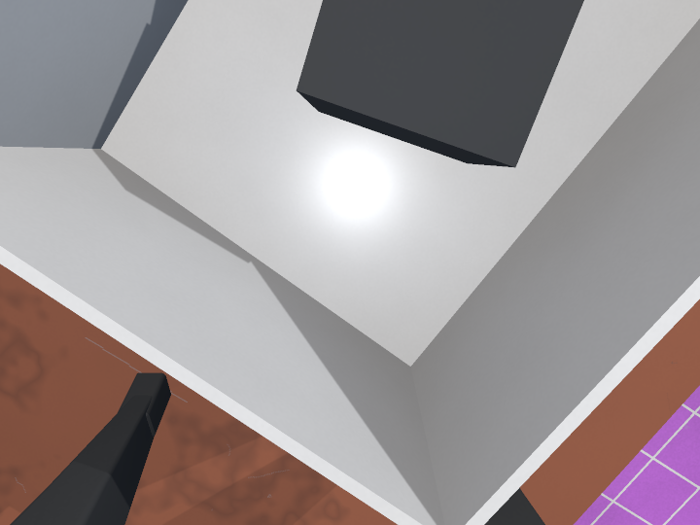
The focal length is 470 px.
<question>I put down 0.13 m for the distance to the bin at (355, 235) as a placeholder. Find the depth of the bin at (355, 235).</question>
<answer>0.134 m</answer>
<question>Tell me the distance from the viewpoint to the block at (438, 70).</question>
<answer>0.084 m</answer>
